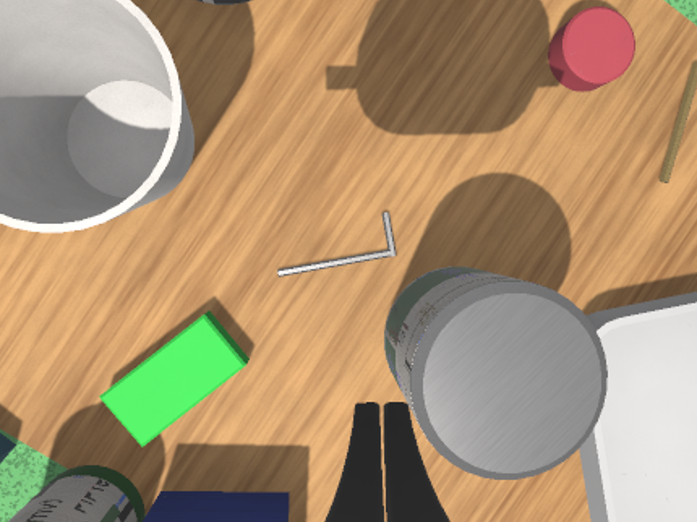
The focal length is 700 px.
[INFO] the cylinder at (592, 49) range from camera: 33 cm
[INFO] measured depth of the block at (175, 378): 34 cm
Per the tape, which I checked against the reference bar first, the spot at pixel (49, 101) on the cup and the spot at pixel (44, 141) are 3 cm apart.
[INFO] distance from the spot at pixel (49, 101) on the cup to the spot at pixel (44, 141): 3 cm
